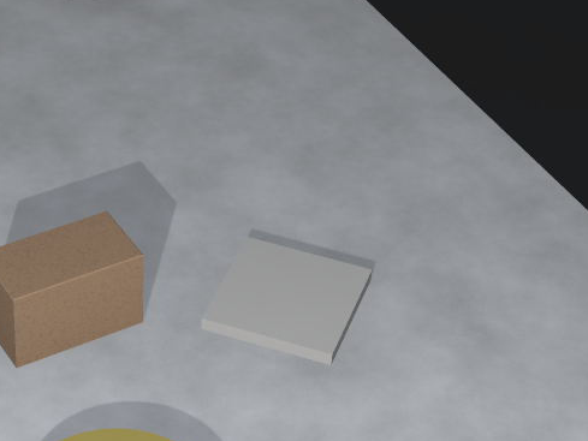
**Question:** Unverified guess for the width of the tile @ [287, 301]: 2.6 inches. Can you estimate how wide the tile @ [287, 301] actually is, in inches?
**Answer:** Approximately 3.4 inches

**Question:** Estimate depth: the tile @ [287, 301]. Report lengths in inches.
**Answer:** Approximately 47 inches

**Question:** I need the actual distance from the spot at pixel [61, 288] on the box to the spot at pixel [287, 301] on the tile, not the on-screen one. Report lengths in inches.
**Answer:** Approximately 6 inches

